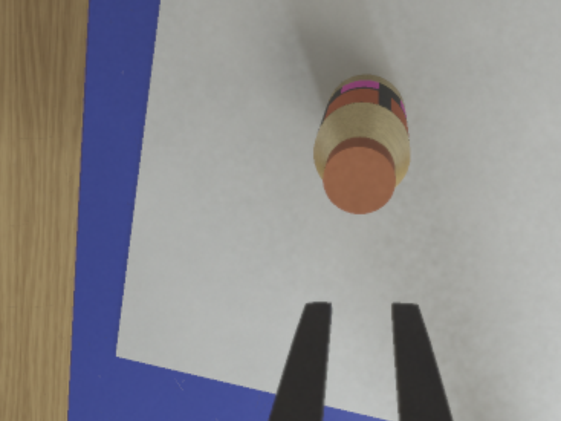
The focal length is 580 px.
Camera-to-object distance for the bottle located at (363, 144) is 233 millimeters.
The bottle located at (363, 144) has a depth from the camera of 233 millimeters.
